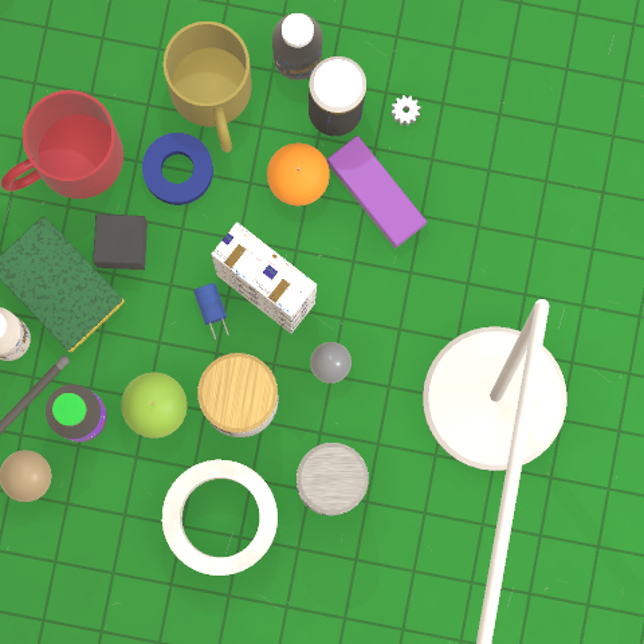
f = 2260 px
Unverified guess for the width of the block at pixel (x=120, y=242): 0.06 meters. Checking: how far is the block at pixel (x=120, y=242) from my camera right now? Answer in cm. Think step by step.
True span ≈ 4.9 cm
Edge pixels: (94, 240), (145, 243)
Apparent span = √((145 - 94)² + (243 - 240)²) = 51 px
Depth = focal length · true span / apparent span = 2260 · 4.9 / 51 = 217.1 cm
